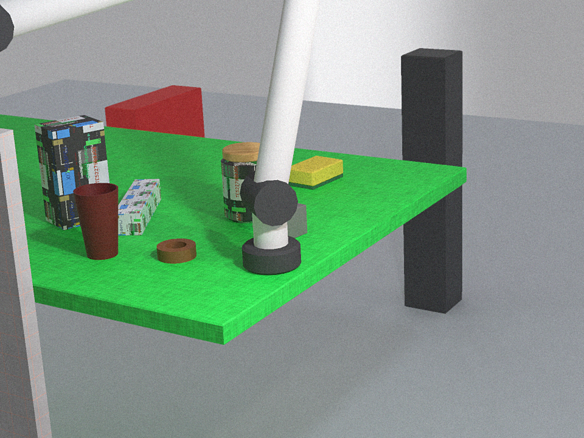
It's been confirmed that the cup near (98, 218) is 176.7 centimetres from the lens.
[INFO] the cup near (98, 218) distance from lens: 176.7 centimetres
